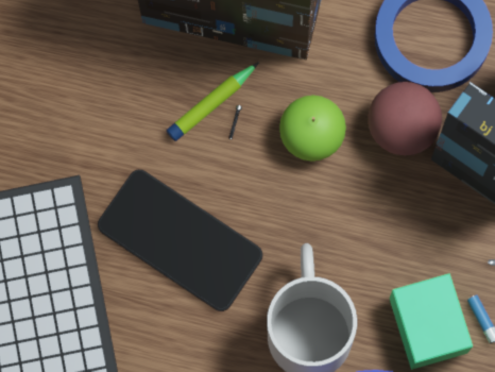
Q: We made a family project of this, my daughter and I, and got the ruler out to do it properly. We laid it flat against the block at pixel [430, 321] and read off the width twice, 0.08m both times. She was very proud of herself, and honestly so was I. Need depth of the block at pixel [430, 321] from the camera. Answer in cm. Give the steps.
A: True span = 8.0 cm, as given
Opposite edges: (400, 330), (461, 311)
Span in pixels = √((461 − 400)² + (330 − 311)²) = 64 px
Focal length ≈ 1970 px
Distance = focal length × true span ÷ span in pixels = 1970 × 8.0 ÷ 64 = 246.2 cm
